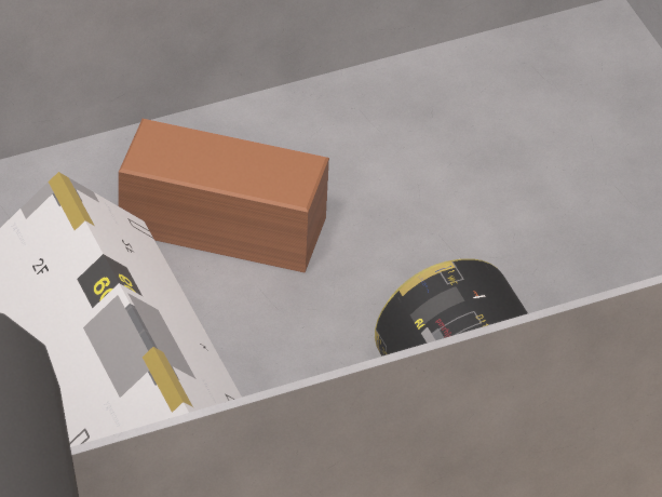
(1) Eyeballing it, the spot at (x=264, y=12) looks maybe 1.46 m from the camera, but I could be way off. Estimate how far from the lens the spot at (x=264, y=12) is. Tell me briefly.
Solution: Roughly 1.98 m.
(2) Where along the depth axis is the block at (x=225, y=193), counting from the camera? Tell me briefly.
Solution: About 1.89 m from the camera.
